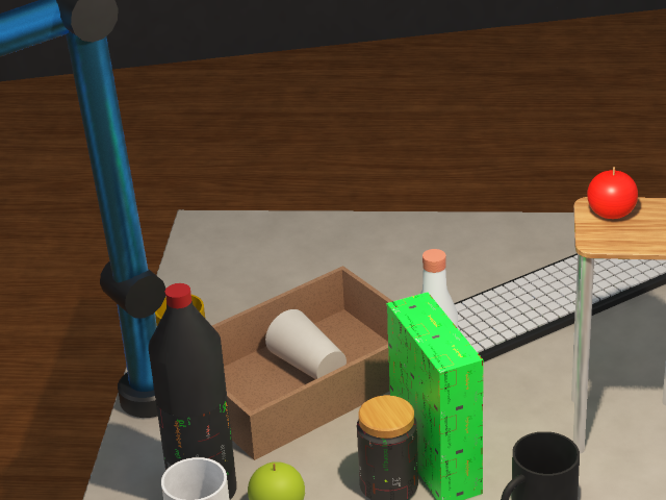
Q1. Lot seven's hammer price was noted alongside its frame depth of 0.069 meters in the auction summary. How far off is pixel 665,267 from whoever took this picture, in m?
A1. 2.34 meters

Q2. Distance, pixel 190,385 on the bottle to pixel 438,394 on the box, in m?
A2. 0.3 meters

